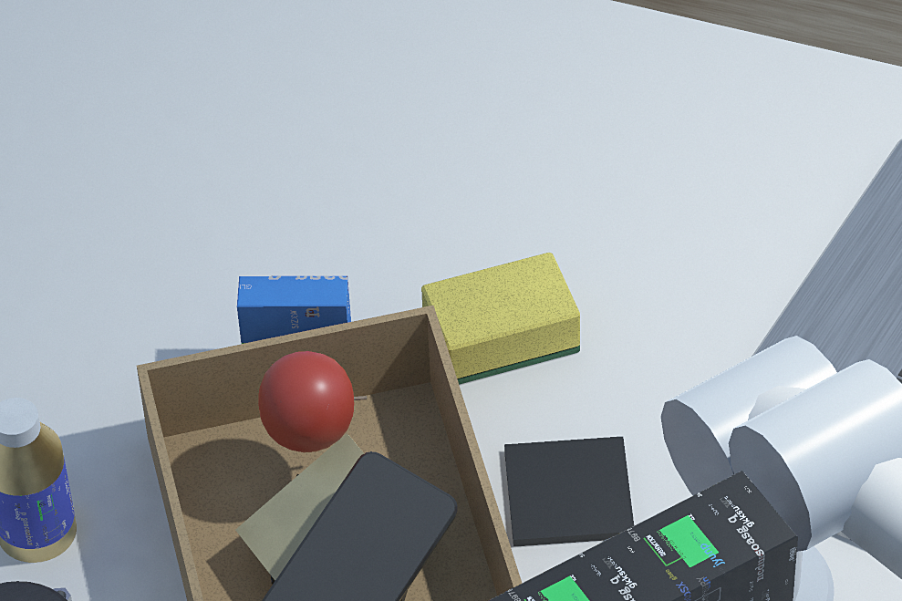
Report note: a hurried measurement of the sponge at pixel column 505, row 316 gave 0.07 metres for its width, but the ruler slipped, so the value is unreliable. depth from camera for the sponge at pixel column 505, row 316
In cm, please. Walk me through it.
Actual span ≈ 9.2 cm
Opposite edges: (443, 334), (572, 299)
Apparent span = sqrt((572 - 443)^2 + (334 - 299)^2) = 134 px
Focal length ≈ 3470 px
Distance from the camera = focal length * actual span / apparent span = 3470 * 9.2 / 134 = 238.2 cm
